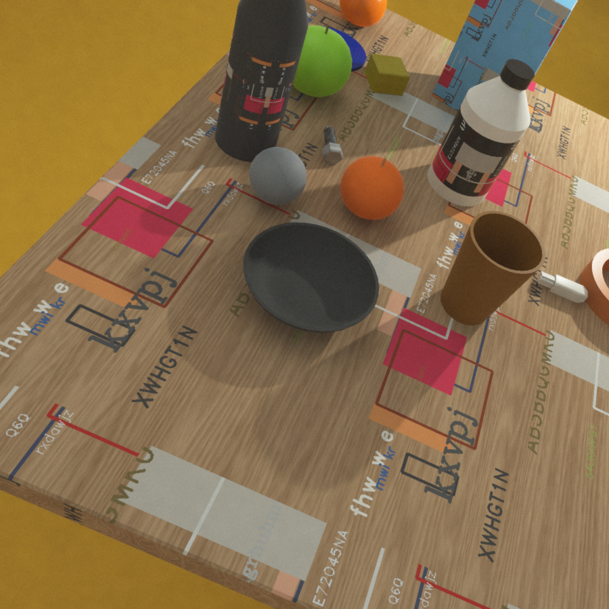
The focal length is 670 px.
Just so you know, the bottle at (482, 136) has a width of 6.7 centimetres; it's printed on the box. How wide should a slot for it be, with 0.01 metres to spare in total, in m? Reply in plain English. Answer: It works out to 0.077 metres.
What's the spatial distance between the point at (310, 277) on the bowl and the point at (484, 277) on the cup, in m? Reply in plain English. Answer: 0.149 metres
